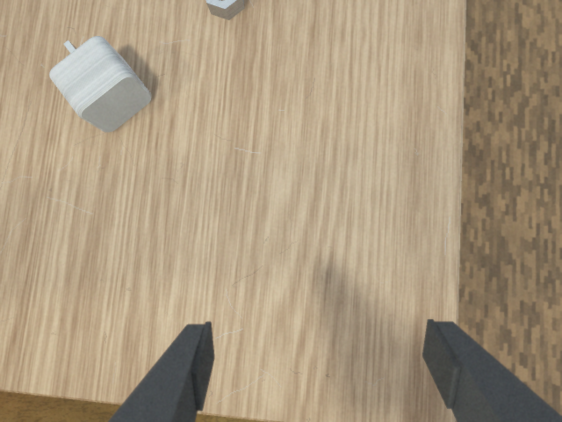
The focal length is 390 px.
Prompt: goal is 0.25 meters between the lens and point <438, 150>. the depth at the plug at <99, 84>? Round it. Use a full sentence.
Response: The plug at <99, 84> is at a depth of 0.24 meters.

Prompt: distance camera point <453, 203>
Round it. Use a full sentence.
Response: Point <453, 203> has a depth from the camera of 0.26 meters.

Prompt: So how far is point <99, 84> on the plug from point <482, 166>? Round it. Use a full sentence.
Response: From point <99, 84> on the plug to point <482, 166> it is 1 meter.

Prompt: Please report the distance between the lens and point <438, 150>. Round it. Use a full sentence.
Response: The camera is separated from point <438, 150> by 0.26 meters.

